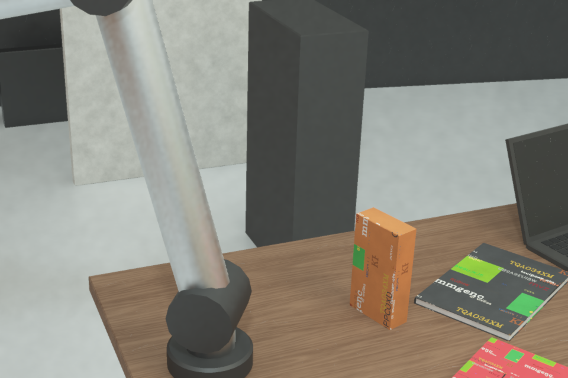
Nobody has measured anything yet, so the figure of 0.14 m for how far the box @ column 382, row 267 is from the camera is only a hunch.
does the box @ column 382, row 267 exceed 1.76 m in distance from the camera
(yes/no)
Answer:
No
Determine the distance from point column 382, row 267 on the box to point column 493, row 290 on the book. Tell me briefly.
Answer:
The distance is about 0.23 m.
